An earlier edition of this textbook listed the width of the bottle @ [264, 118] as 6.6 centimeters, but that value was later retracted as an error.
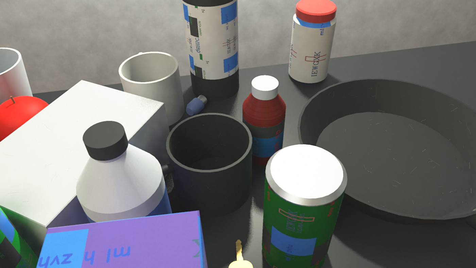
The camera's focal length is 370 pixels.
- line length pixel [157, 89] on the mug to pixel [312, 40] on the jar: 23.5 centimeters.
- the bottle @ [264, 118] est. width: 4.9 centimeters.
